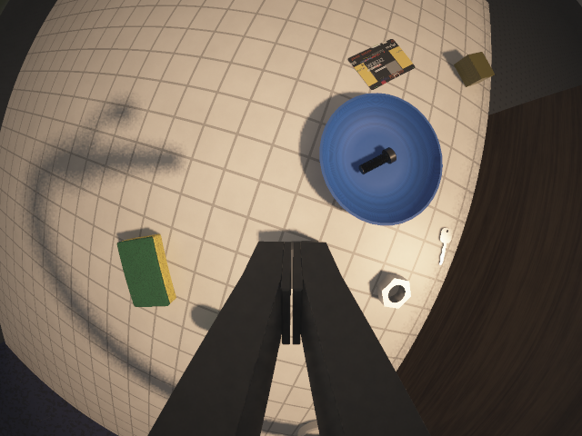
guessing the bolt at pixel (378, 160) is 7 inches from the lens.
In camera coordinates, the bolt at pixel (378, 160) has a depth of 11 inches.
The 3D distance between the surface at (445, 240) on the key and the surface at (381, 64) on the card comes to 10 inches.
